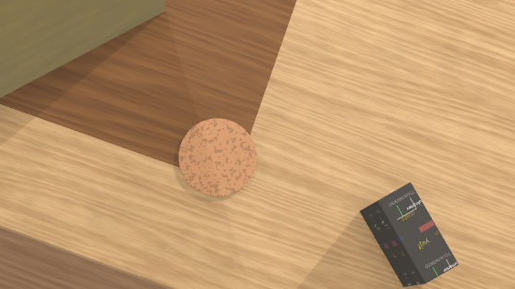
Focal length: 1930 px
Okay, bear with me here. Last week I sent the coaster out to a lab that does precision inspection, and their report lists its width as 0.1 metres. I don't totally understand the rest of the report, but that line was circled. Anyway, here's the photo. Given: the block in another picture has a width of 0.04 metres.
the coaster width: 0.1 metres.
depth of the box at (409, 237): 2.3 metres.
